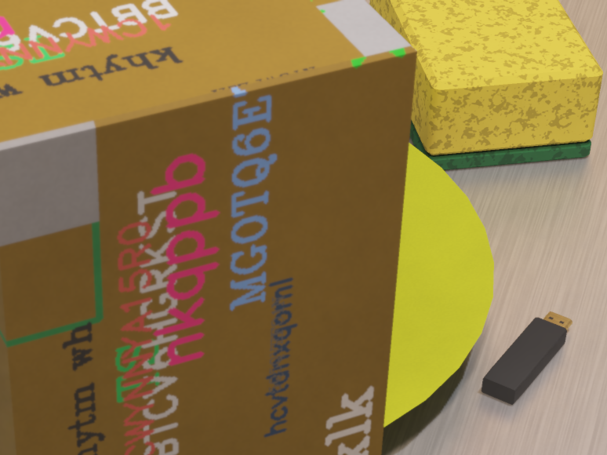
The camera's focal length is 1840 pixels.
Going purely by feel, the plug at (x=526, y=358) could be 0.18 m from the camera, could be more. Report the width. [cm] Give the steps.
Distance from the camera ~ 55.3 cm
Endpoints: (512, 344), (542, 369)
Size in pixels = sqrt((542 - 512)**2 + (369 - 344)**2) = 39 px
Real size = distance from the camera * size in pixels / focal length = 55.3 * 39 / 1840 = 1.2 cm
